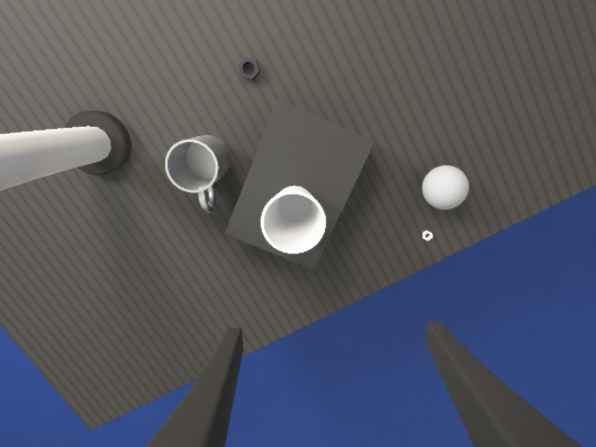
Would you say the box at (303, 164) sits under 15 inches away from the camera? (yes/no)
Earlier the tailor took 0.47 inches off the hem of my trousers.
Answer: No.
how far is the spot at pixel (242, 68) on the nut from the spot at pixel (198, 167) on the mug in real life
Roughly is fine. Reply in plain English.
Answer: The straight-line distance between the spot at pixel (198, 167) on the mug and the spot at pixel (242, 68) on the nut is 6 inches.
